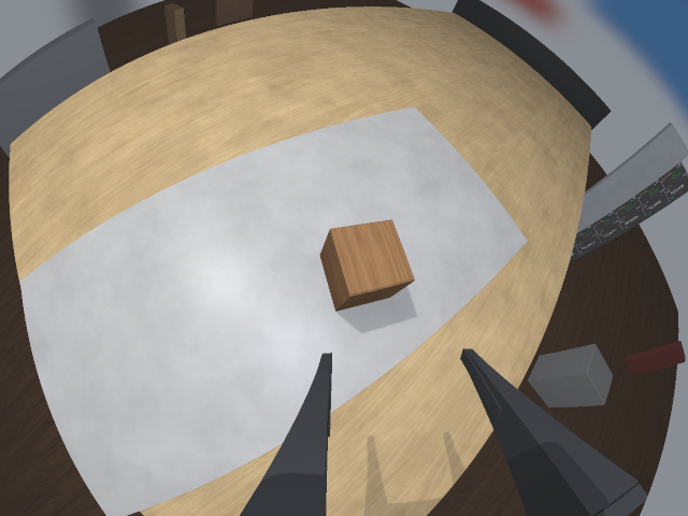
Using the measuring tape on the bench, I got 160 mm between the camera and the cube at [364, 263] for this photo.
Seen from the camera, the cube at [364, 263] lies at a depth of 160 mm.
